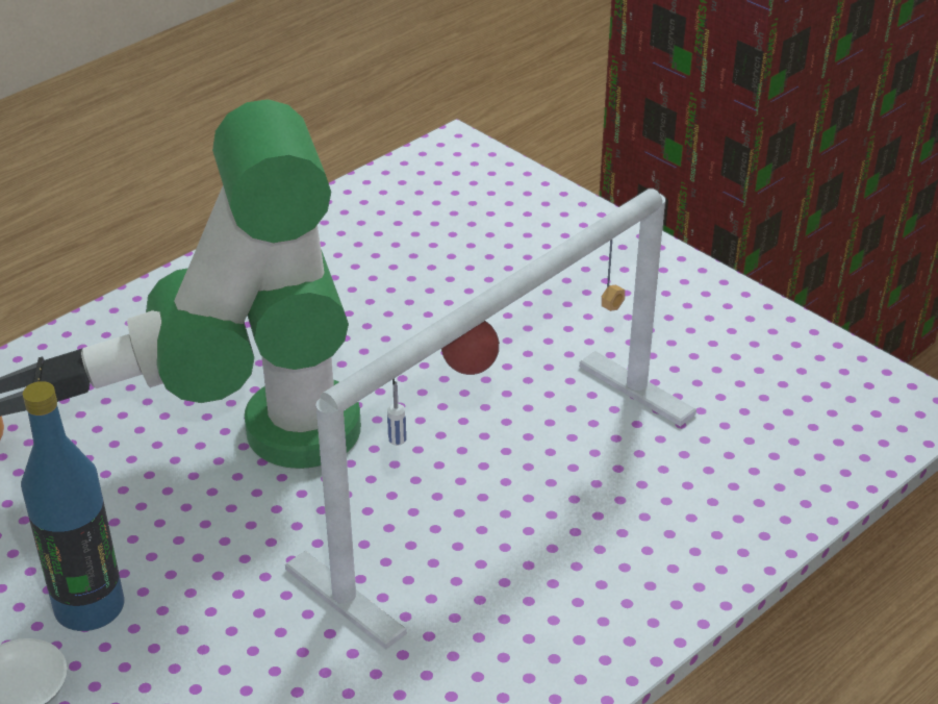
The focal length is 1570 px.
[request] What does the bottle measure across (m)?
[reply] about 0.07 m
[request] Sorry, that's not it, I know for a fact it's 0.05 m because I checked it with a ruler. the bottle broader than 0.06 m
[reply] no
